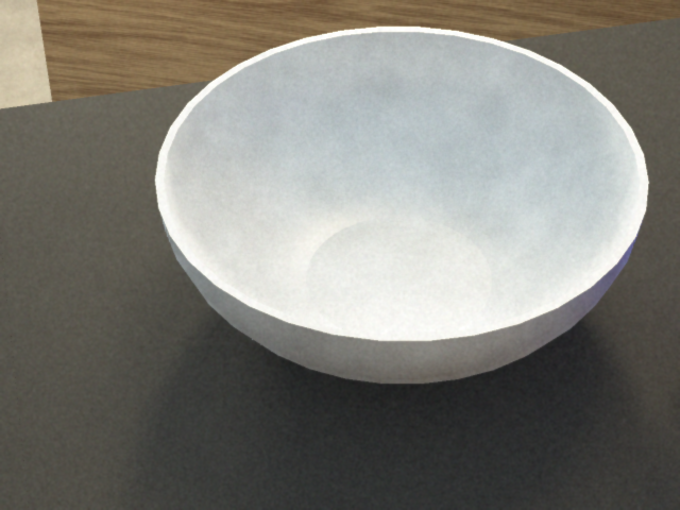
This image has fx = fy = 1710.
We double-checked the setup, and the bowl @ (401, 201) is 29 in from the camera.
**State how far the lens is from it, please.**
29 in

